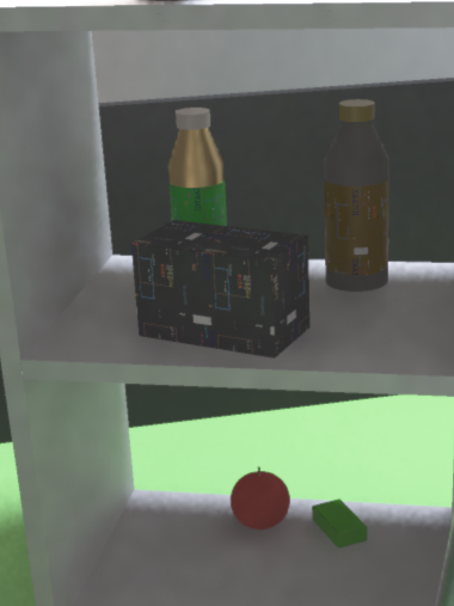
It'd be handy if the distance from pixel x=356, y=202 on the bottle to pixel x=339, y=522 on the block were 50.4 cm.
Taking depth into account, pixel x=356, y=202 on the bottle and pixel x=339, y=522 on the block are 33.1 cm apart.
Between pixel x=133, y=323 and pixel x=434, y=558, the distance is 37.9 cm.
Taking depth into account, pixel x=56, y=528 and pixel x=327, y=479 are 37.9 cm apart.
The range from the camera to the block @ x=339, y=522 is 113 cm.
